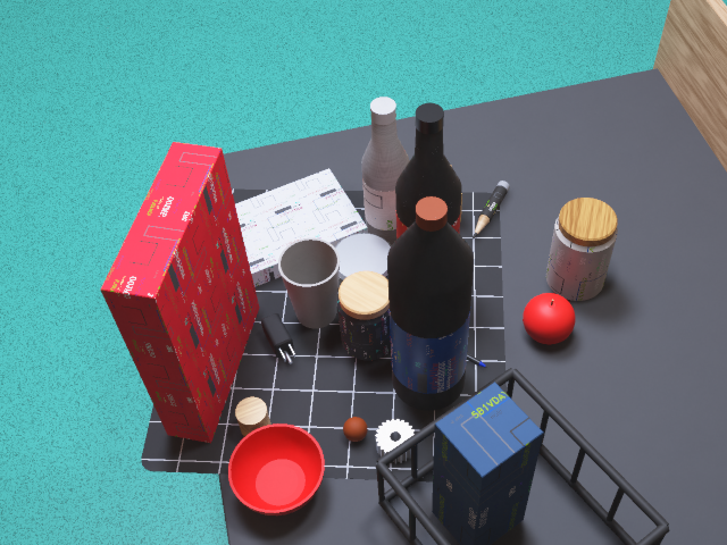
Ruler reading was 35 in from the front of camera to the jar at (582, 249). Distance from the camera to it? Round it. 35 in
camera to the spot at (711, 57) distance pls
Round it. 41 in
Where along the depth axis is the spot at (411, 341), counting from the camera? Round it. 31 in
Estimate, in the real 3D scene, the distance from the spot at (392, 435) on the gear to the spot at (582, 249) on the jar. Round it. 10 in
